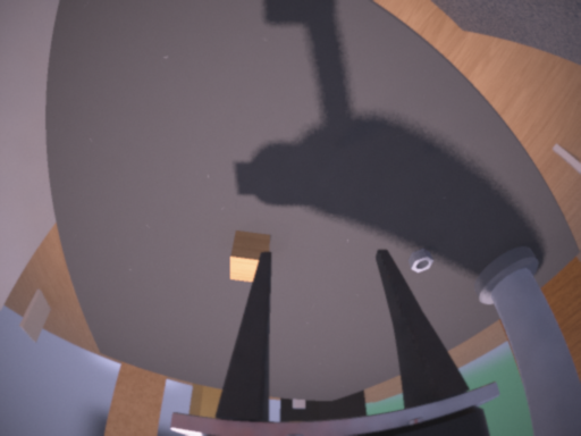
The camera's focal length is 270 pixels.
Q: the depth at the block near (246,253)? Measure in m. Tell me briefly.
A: That's 0.187 meters.
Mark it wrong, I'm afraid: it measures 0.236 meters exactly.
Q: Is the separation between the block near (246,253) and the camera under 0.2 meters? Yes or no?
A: no
